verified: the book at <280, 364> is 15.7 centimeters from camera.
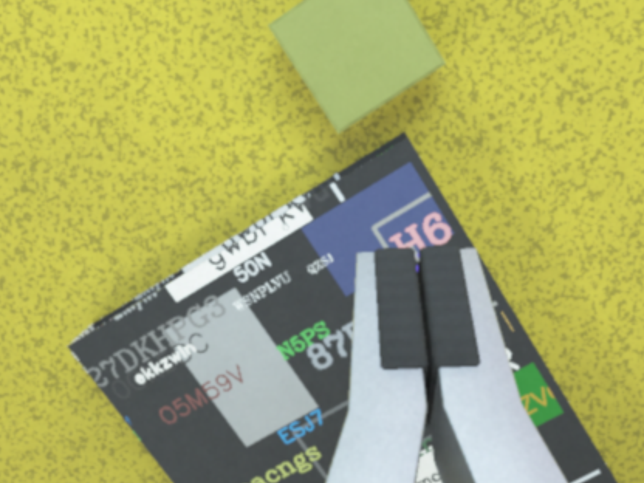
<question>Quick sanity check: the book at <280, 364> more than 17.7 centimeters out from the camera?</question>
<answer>no</answer>
